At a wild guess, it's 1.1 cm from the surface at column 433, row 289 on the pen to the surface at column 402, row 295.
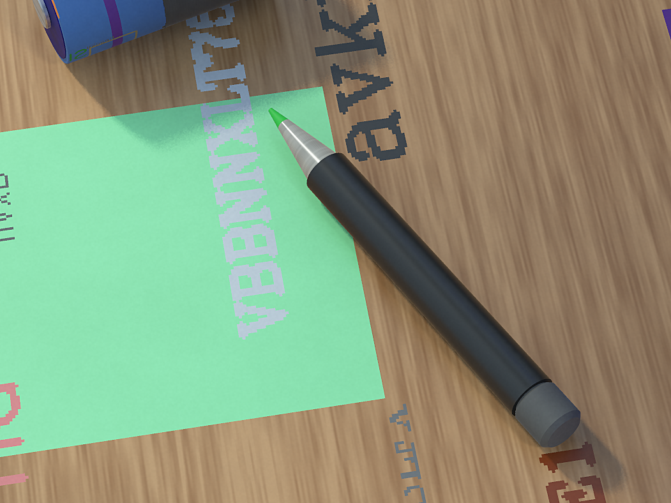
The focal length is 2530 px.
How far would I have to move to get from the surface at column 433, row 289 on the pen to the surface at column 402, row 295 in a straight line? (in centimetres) 1.2 cm
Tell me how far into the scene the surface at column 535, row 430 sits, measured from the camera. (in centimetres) 48.3 cm
